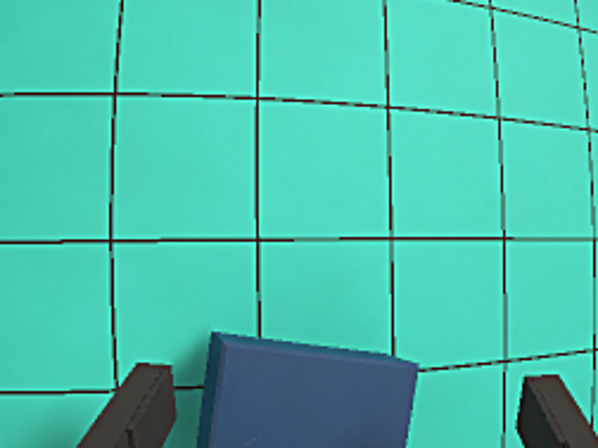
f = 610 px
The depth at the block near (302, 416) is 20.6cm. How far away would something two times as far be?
That would be 41.2cm.
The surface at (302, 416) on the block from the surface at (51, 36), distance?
I get 17.6cm.
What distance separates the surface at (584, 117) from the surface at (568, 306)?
10cm
